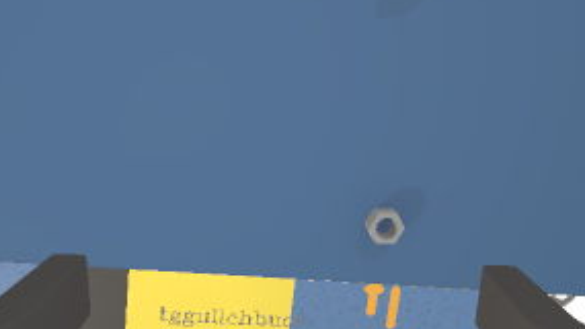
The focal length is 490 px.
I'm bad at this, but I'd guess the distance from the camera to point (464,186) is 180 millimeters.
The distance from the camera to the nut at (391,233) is 199 millimeters.
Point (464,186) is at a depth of 202 millimeters.
